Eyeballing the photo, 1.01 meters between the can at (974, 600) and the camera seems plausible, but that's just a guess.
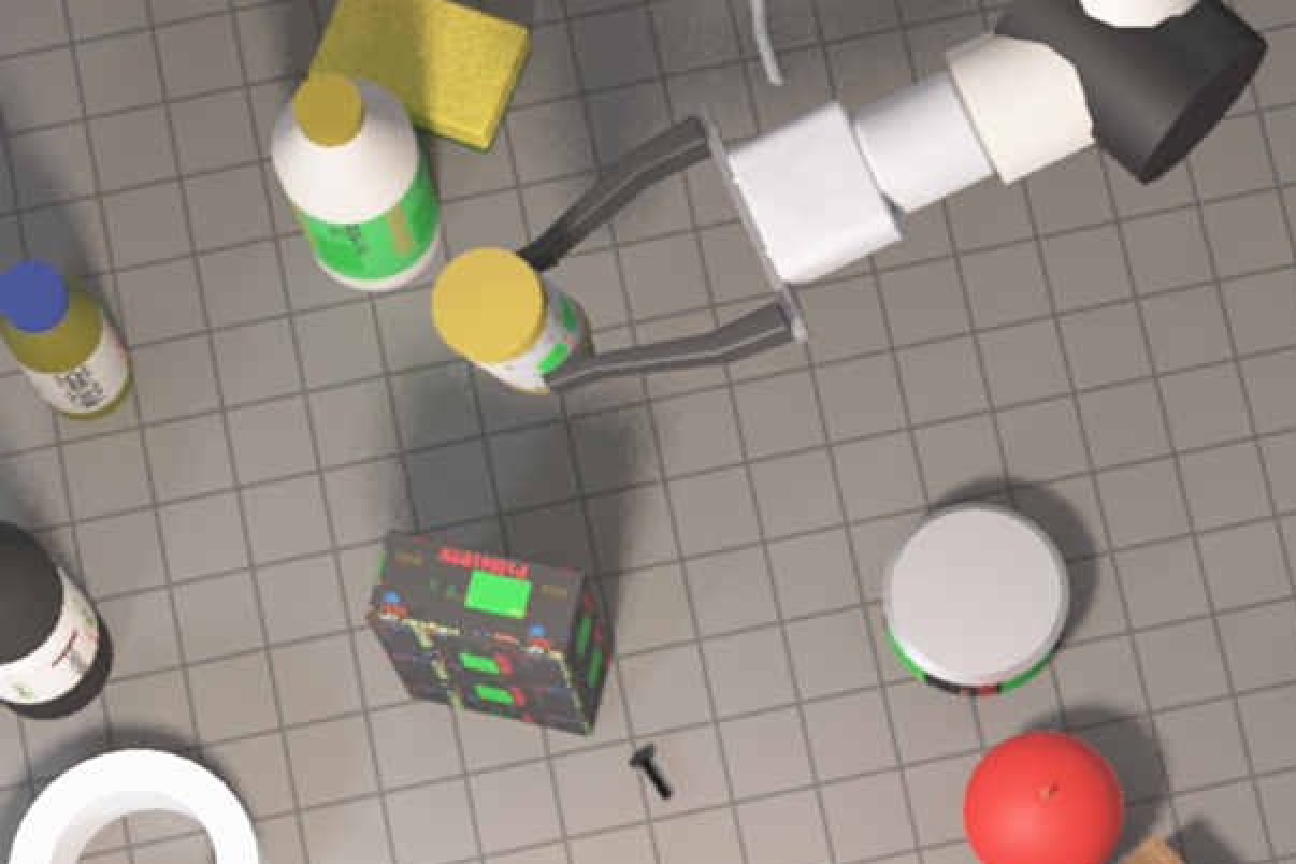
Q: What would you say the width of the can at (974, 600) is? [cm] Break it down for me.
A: Depth ≈ 192.2 cm
Opposite edges: (885, 588), (1066, 611)
Apparent size = √((1066 - 885)² + (611 - 588)²) = 182 px
Focal length ≈ 4240 px
Physical size = depth · apparent size / focal length = 192.2 · 182 / 4240 = 8.3 cm
